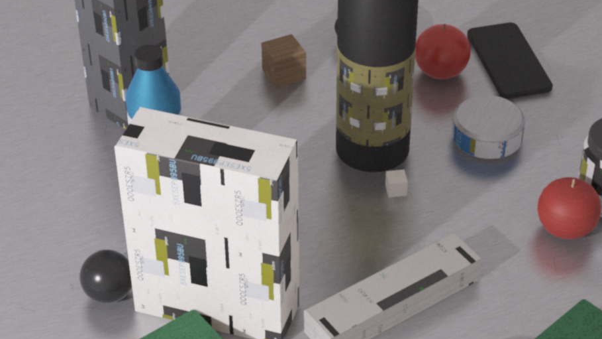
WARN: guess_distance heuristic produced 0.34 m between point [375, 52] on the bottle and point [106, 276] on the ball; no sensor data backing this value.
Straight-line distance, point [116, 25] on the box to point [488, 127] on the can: 0.45 m.
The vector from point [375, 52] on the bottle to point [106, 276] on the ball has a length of 0.37 m.
